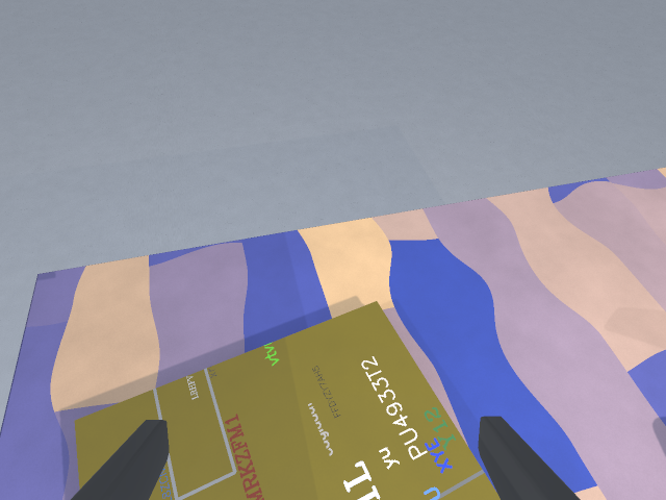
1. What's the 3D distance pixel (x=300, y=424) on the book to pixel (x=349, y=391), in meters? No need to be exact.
0.03 metres
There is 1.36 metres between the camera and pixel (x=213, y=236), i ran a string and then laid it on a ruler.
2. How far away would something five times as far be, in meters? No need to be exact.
6.8 metres
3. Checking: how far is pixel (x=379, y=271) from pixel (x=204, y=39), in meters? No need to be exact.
2.39 metres
